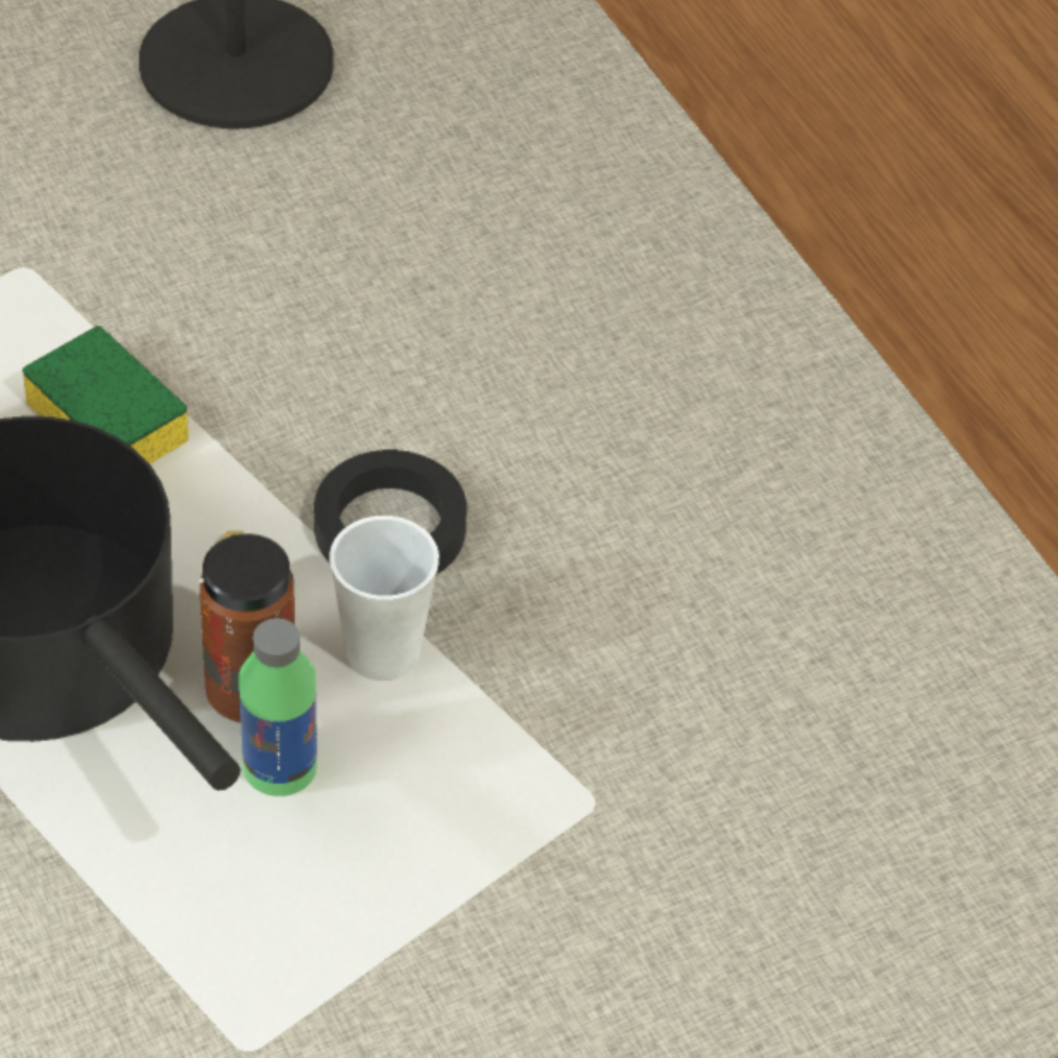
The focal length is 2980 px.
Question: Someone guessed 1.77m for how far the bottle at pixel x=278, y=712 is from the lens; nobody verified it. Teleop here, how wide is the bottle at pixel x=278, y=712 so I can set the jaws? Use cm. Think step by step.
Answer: Distance ≈ 194.8 cm
Opposite edges: (240, 709), (315, 706)
Size in pixels = √((315 - 240)² + (709 - 706)²) = 75 px
Real size = distance · size in pixels / focal length = 194.8 · 75 / 2980 = 4.9 cm
